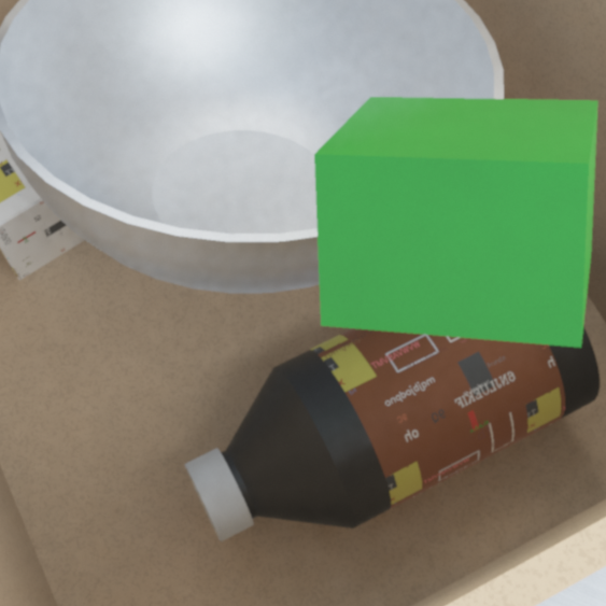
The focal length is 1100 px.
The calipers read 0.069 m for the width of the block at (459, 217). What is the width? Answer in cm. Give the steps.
Physical size: about 6.9 cm (your figure)
Answer: 6.9 cm
